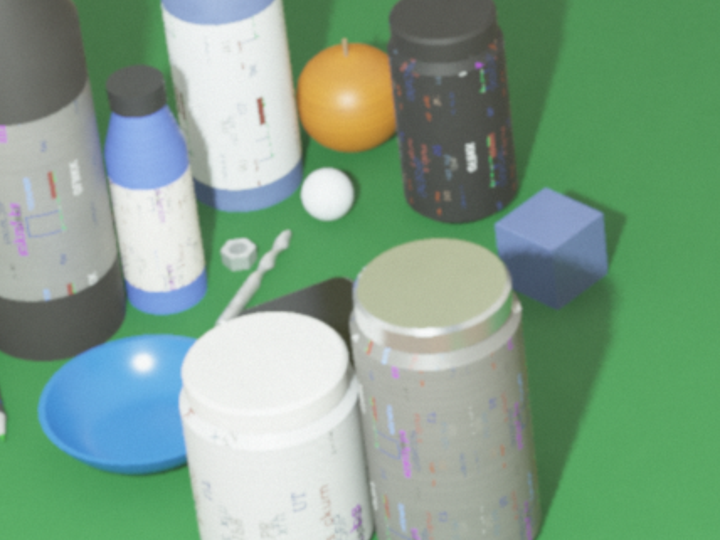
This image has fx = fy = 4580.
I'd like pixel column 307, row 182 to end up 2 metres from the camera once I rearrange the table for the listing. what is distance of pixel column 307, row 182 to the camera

~2.45 metres

